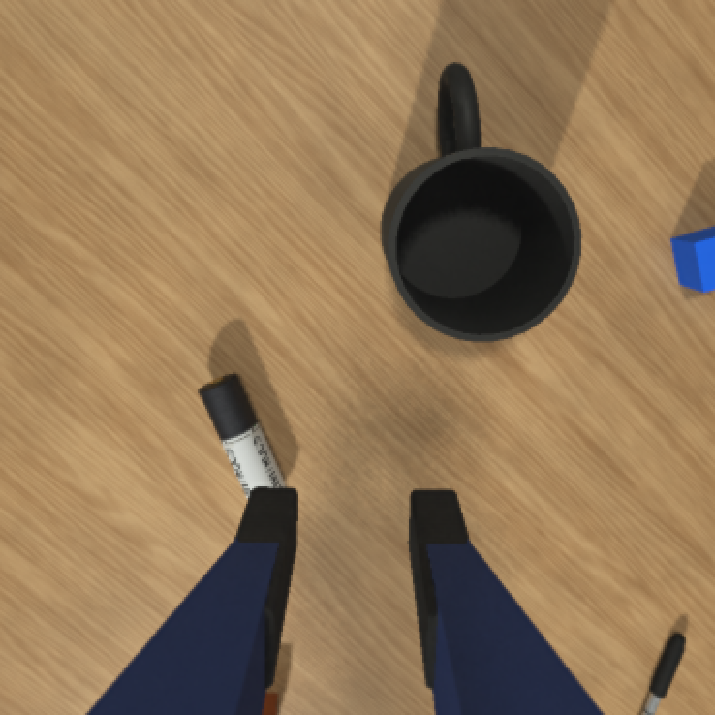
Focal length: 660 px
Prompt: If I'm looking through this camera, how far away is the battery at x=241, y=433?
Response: 34 cm

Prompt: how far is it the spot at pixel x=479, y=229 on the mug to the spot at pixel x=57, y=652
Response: 33.3 cm

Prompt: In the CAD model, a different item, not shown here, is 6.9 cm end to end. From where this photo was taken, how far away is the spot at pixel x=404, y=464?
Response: 36.7 cm

